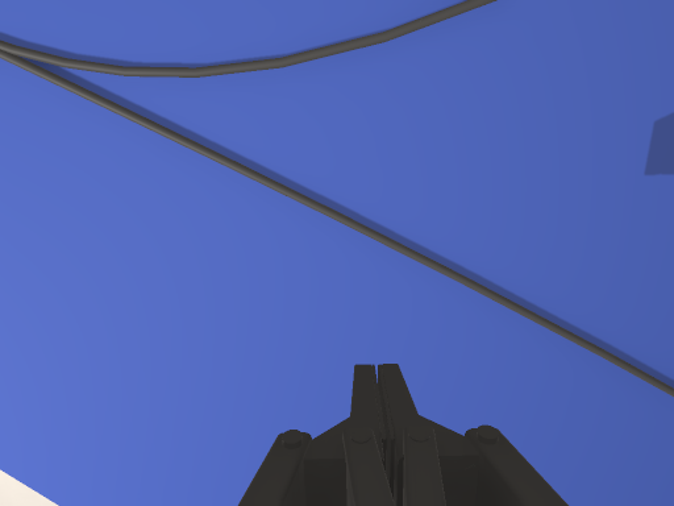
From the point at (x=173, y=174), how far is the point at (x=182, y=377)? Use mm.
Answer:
~112mm
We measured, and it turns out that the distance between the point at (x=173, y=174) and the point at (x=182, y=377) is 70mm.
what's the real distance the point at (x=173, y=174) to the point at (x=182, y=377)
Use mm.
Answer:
70mm
